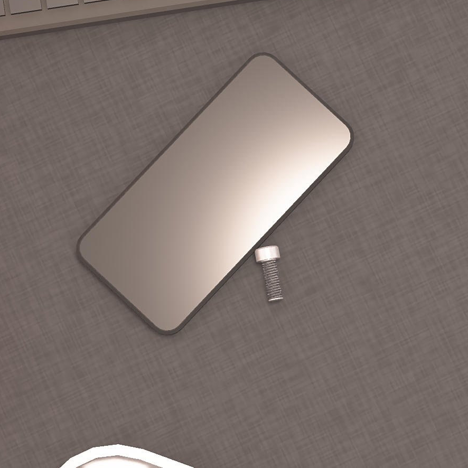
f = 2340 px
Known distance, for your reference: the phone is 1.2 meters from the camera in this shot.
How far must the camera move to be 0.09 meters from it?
1.11 meters
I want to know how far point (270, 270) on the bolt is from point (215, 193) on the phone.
0.049 meters
